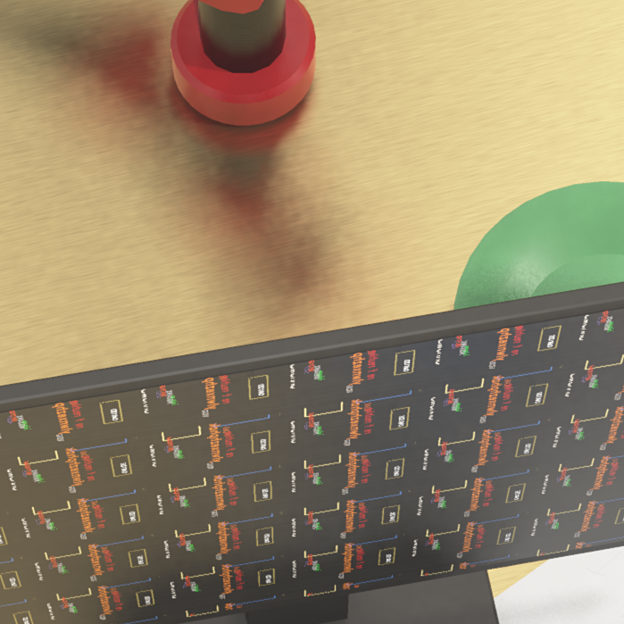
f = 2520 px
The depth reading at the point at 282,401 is 107.2 cm.
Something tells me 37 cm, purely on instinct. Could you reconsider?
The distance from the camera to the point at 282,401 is 107.2 cm.
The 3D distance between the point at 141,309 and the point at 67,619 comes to 26.2 cm.
